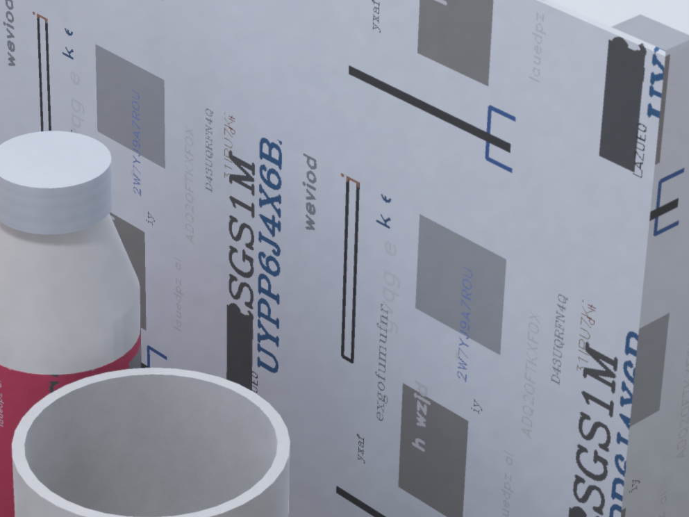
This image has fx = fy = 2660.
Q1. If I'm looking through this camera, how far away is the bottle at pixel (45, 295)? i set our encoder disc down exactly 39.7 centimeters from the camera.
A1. roughly 65.7 centimeters

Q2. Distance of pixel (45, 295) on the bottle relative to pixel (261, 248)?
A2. roughly 6.9 centimeters

